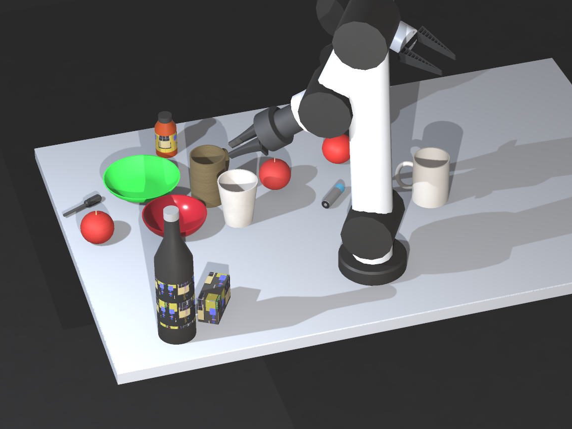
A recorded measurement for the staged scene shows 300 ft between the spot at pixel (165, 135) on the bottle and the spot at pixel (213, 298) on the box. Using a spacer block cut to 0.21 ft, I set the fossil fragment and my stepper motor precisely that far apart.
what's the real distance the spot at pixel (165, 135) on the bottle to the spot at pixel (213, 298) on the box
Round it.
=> It looks closer to 2 ft, so I'd double-check that 300 ft.
